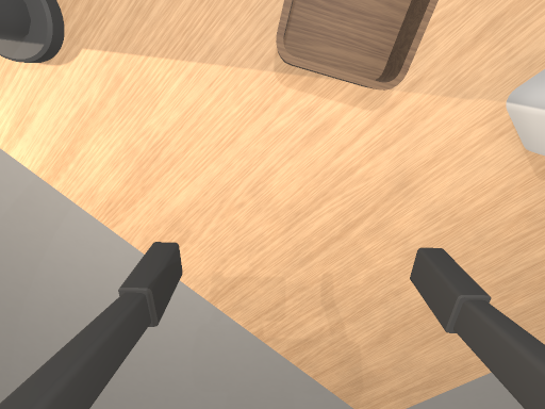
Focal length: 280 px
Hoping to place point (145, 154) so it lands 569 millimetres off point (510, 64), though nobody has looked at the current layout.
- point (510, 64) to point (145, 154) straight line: 431 millimetres
